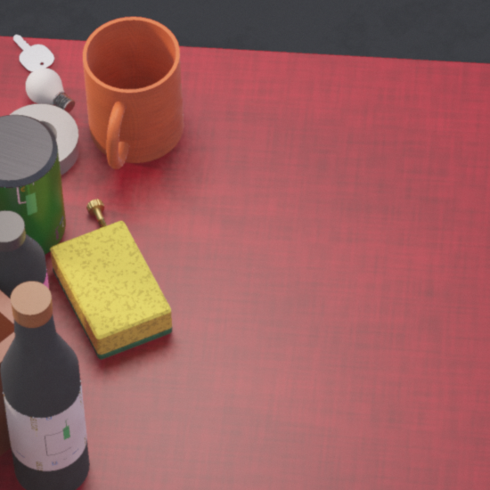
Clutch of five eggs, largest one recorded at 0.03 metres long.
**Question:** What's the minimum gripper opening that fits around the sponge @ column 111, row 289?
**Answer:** Around 0.07 metres.

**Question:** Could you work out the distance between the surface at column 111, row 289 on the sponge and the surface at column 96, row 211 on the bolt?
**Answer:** Around 0.1 metres.

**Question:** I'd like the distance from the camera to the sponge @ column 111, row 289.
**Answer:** Around 2.77 metres.

